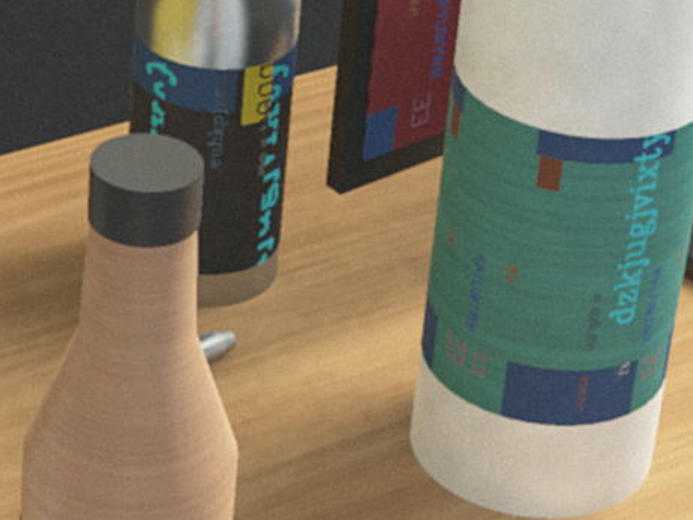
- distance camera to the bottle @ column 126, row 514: 31.6in
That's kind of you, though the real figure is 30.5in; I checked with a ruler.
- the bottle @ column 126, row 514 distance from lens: 30.5in
